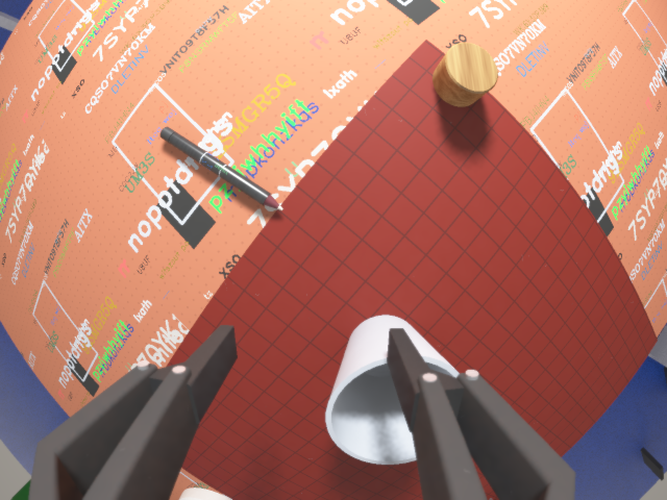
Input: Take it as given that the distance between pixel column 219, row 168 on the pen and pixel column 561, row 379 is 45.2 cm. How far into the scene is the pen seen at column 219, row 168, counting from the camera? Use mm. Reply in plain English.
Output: The depth is 256 mm.
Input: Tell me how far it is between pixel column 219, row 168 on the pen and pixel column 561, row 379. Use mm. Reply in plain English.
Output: Straight line: 452 mm.
